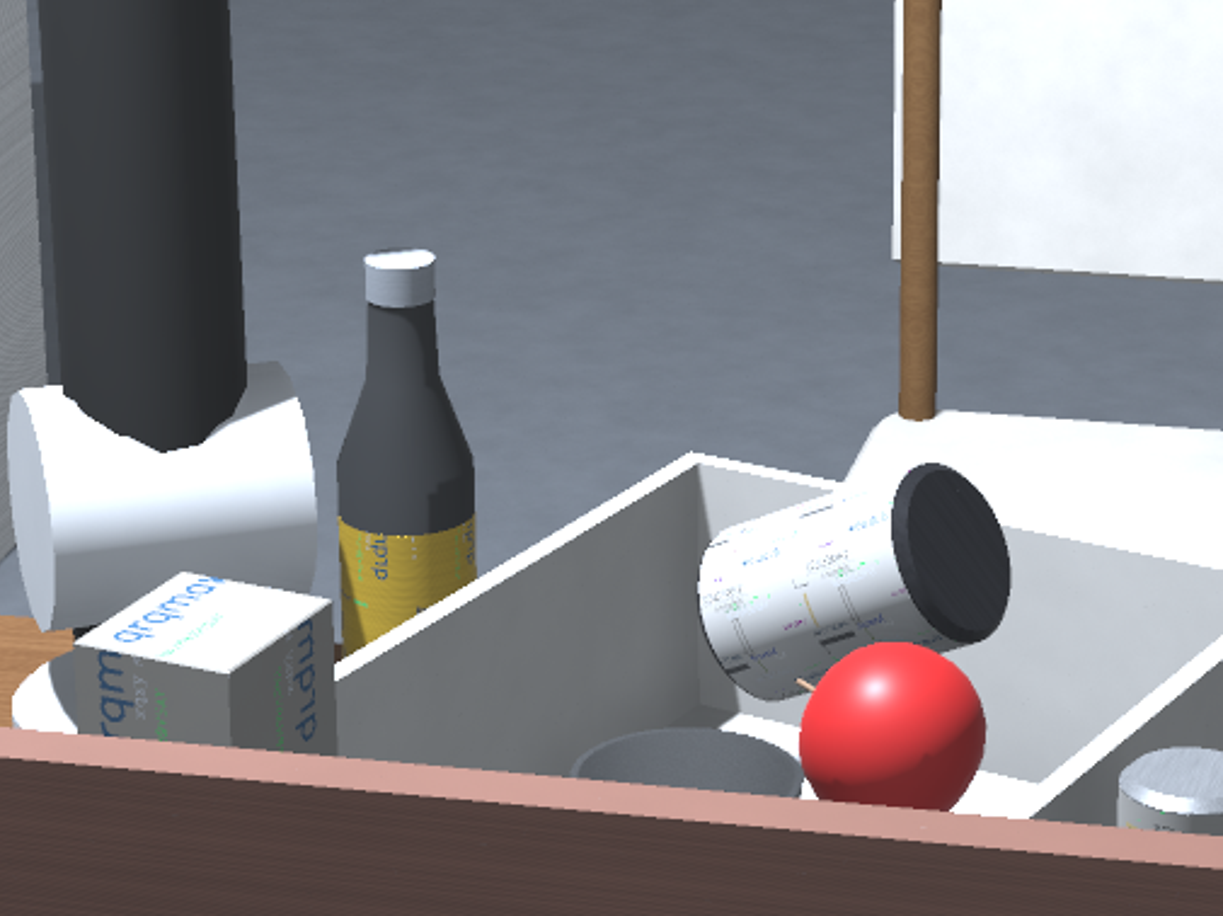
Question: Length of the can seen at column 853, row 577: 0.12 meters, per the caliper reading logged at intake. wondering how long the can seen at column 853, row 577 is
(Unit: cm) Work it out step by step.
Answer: Physical size ≈ 12.0 cm (as stated)
There's nothing to calculate: the length is 12.0 cm.
